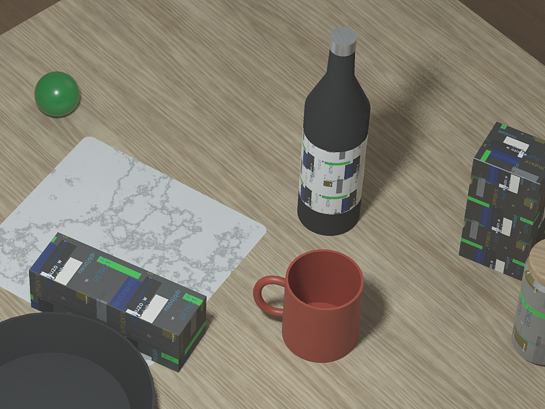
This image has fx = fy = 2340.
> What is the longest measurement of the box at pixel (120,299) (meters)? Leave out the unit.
0.21
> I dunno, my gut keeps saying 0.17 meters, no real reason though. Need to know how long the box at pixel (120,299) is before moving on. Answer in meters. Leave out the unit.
0.21
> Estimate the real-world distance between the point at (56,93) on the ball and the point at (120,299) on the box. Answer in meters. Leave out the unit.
0.35
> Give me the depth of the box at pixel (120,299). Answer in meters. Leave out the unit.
2.65
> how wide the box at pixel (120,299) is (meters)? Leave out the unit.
0.08
